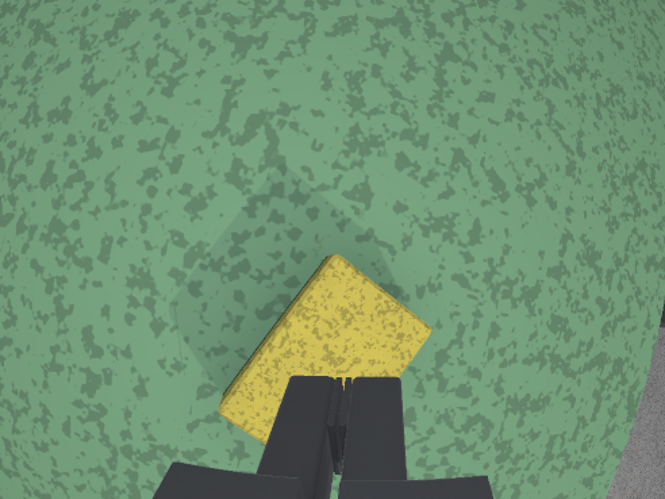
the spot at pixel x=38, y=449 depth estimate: 19 cm
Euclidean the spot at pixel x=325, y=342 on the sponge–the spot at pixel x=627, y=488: 184 cm
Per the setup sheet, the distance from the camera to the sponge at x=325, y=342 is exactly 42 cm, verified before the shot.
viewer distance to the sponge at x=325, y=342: 42 cm
